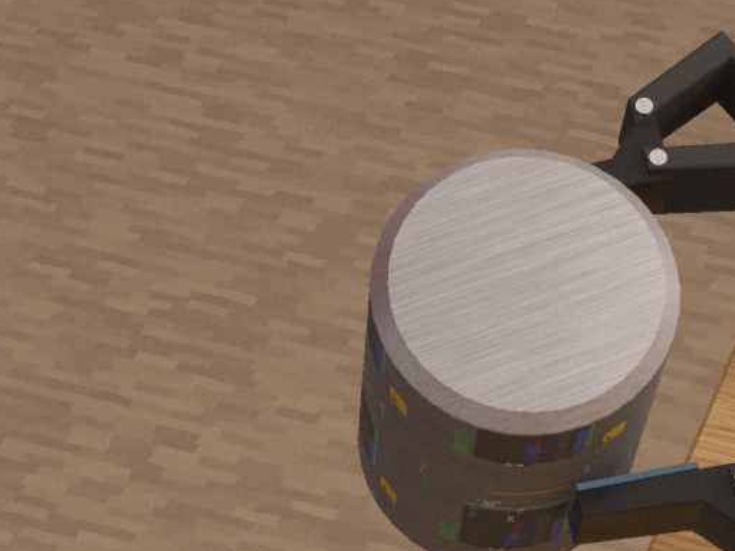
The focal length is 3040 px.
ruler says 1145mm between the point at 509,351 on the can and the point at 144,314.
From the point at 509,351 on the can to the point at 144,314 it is 1145mm.
